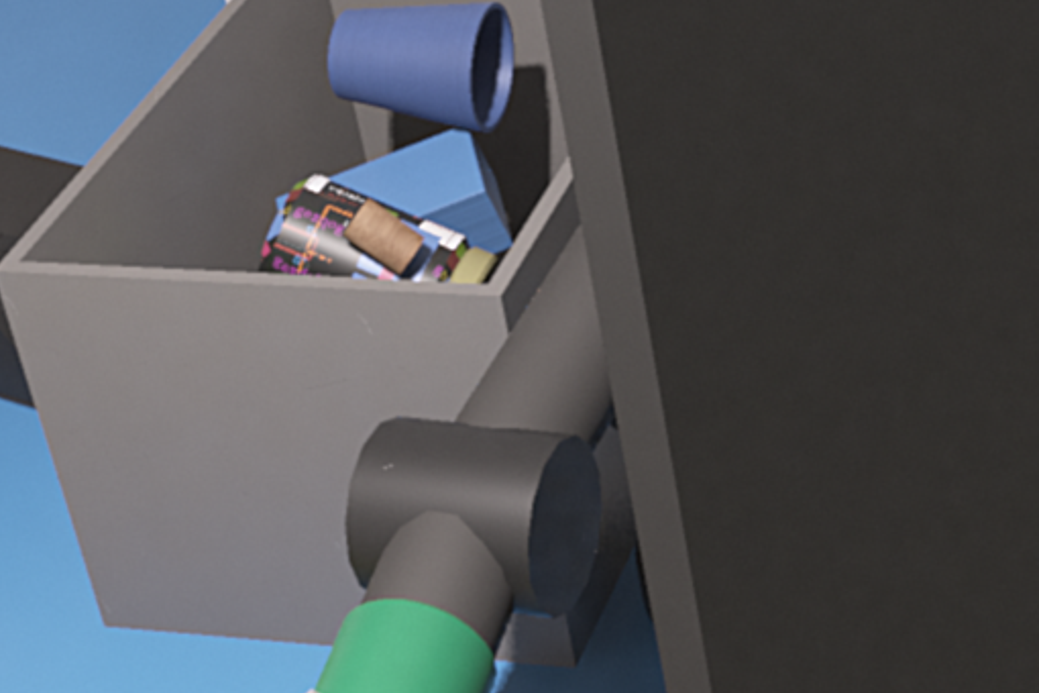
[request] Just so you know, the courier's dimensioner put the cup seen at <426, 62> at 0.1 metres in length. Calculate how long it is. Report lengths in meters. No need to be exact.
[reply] 0.1
